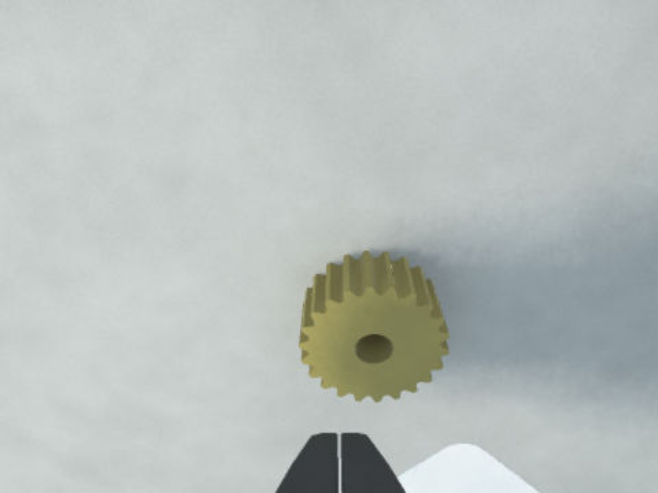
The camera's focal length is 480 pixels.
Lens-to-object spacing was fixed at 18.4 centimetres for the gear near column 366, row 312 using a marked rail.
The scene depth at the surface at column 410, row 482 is 27.6 centimetres.
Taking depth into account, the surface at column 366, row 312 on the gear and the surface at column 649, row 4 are 13.9 centimetres apart.
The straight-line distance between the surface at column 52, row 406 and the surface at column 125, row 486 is 7.1 centimetres.
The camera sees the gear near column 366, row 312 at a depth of 18.4 centimetres.
